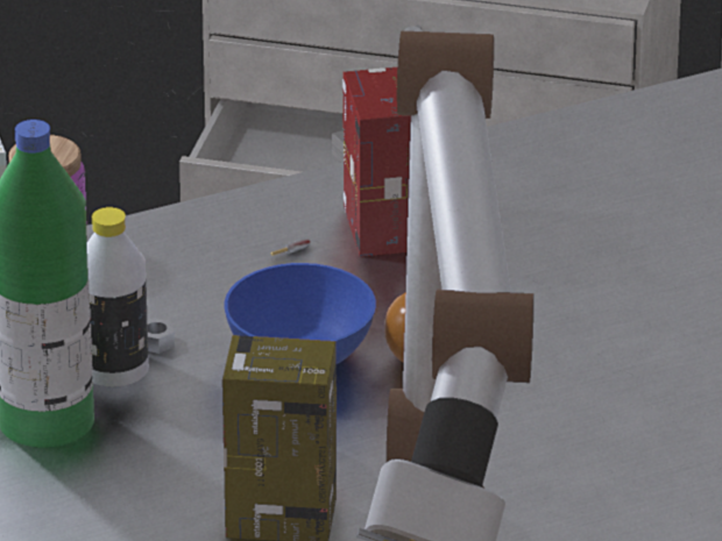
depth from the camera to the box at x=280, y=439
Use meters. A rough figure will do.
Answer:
3.9
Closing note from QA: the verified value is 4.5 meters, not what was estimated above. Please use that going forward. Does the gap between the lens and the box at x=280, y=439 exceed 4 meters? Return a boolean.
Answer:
True
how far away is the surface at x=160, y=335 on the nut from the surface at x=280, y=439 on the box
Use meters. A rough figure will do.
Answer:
0.4
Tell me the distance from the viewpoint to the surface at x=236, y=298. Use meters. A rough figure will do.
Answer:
4.9
